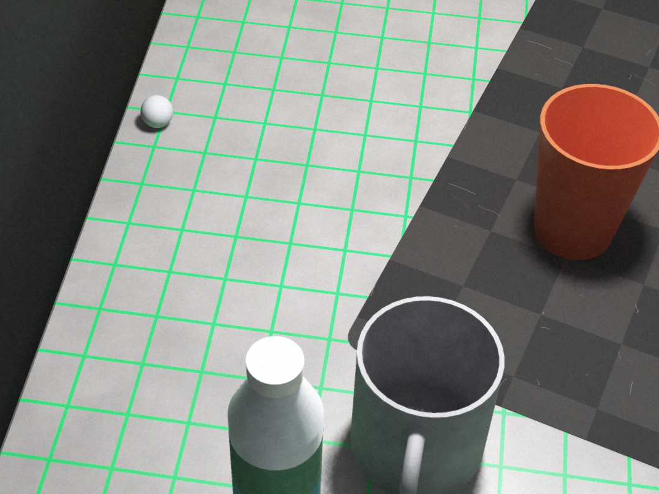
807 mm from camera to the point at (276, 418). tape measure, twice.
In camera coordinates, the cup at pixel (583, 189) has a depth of 1045 mm.
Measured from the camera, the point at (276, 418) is 807 mm away.
